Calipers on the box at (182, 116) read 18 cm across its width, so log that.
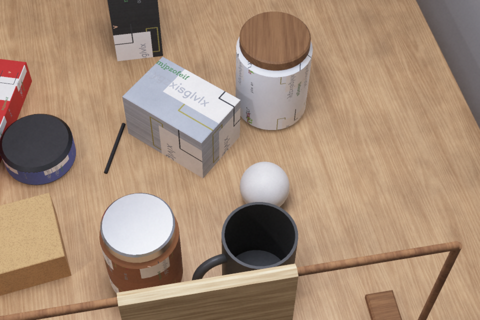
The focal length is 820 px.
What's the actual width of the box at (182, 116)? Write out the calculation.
Actual span ≈ 18.0 cm (given)
So the width is 18.0 cm.
